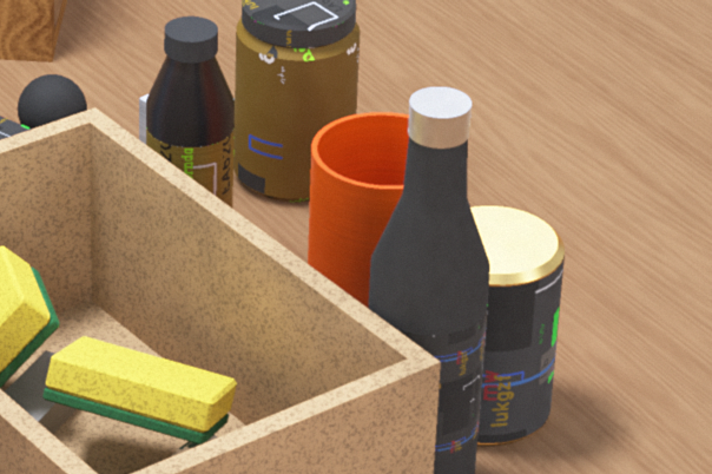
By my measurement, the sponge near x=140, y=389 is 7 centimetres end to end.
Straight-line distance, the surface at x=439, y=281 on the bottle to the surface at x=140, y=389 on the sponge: 12 centimetres.
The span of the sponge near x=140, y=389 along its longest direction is 7 centimetres.
